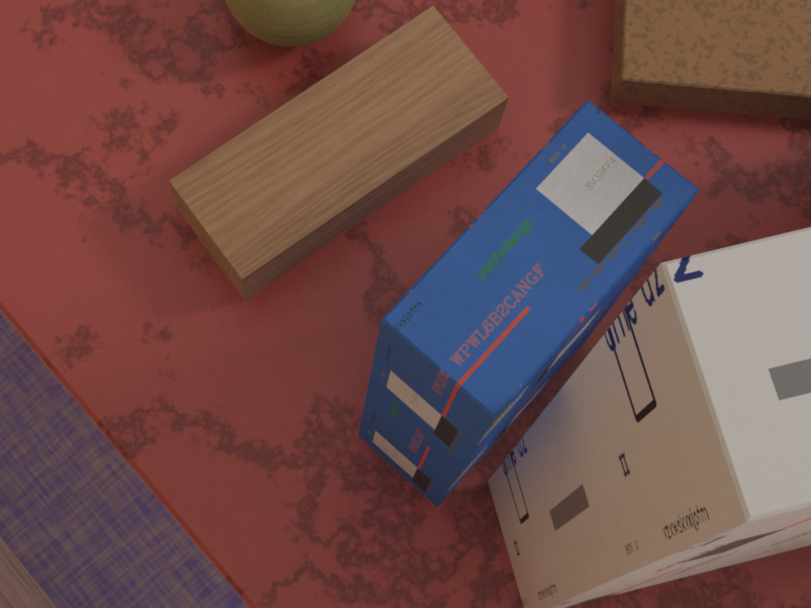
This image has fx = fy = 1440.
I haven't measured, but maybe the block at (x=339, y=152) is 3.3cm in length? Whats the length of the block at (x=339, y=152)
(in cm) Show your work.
Distance: about 57.7 cm
Edges: (203, 243), (475, 57)
Apparent size = sqrt((475 - 203)^2 + (243 - 57)^2) = 330 px
True size = distance * apparent size / focal length = 57.7 * 330 / 1440 = 13.2 cm
